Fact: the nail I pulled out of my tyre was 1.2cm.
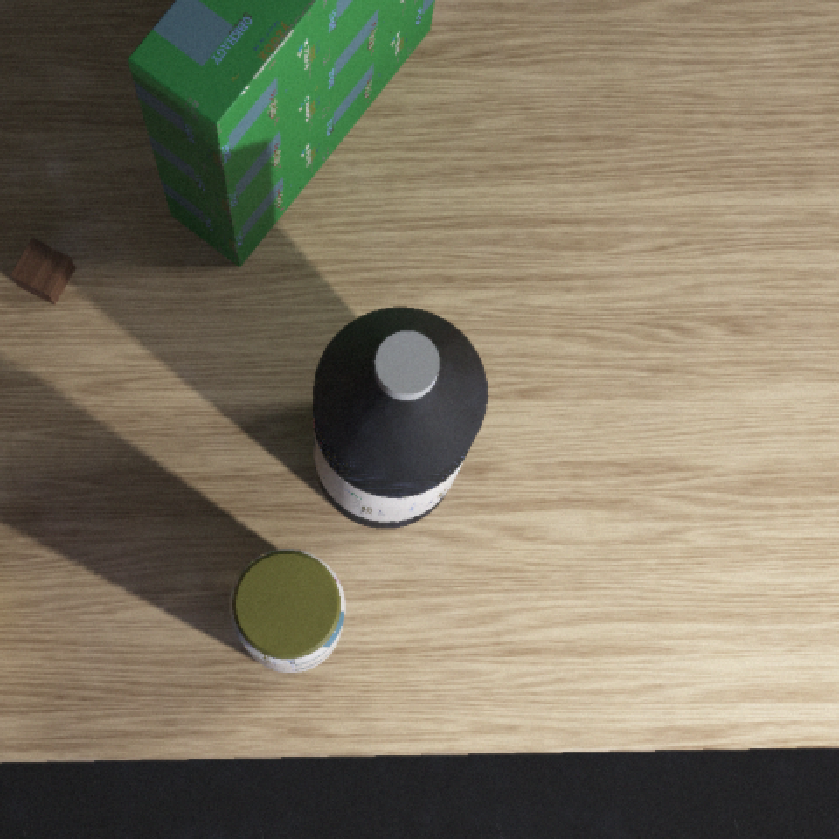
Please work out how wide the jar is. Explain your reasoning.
Distance ≈ 105.9 cm
Edge pixels: (229, 610), (345, 610)
Size in pixels = 345 − 229 = 116 px
Focal length ≈ 1980 px
Physical size = distance × size in pixels ÷ focal length = 105.9 × 116 ÷ 1980 = 6.2 cm
